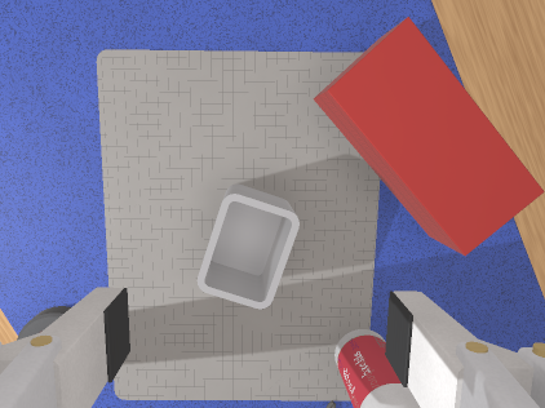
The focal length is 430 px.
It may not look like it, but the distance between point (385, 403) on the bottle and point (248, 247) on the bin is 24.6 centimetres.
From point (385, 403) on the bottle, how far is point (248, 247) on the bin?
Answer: 24.6 centimetres
